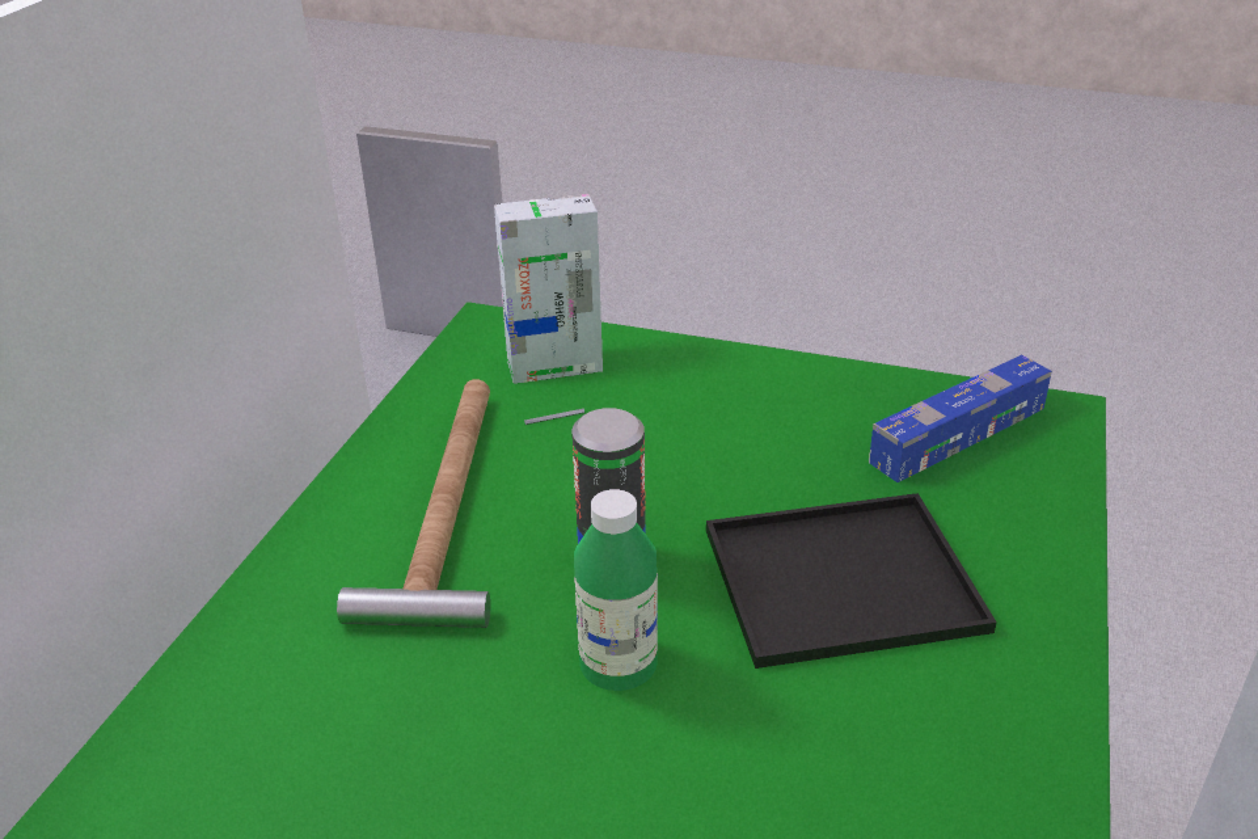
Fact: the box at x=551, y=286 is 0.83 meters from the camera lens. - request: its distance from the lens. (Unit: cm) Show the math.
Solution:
Distance: about 83.0 cm (from the question)
There's nothing to calculate: the depth is 83.0 cm.
